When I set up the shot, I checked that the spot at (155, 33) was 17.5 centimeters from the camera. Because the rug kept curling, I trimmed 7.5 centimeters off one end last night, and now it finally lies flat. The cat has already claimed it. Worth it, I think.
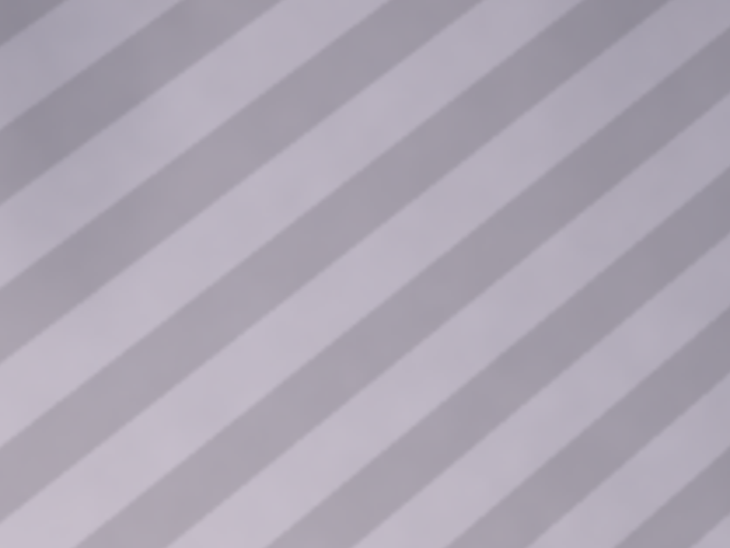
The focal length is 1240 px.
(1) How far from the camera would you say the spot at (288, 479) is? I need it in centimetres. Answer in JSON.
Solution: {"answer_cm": 18.7}
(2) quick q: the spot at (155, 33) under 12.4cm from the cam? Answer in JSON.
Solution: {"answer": false}
